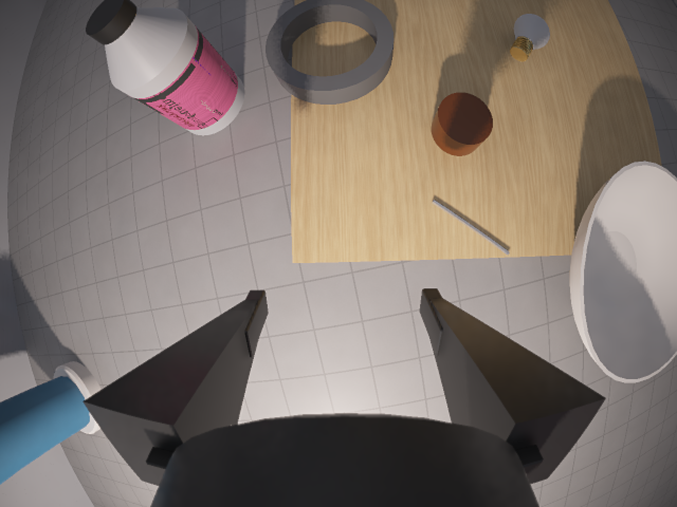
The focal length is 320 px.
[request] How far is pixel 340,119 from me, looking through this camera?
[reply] 23 centimeters
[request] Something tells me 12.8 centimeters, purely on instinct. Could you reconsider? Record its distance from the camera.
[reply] 23 centimeters
